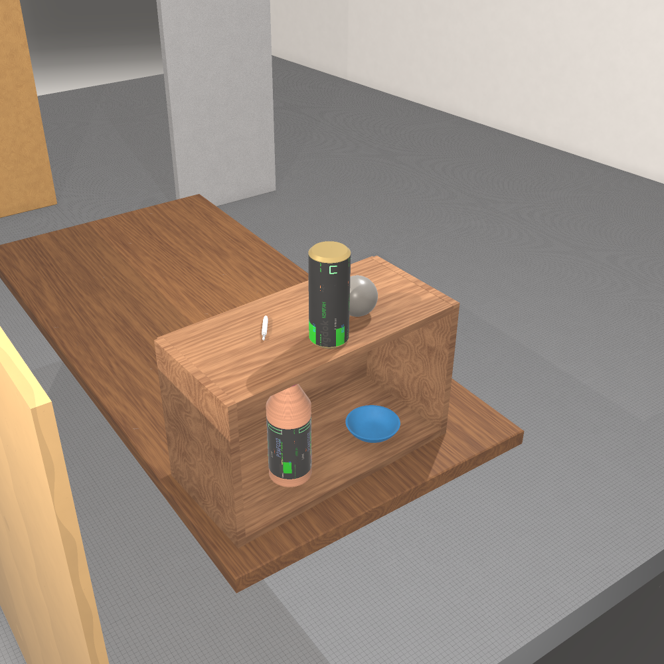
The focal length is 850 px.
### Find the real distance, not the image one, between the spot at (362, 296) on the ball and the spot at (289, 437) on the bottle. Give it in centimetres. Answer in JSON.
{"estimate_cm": 21.8}

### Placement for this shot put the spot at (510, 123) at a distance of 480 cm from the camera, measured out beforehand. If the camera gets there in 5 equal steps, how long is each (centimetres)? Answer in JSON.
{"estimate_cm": 96}

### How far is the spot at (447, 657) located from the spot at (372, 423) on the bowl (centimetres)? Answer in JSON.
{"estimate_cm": 87.6}

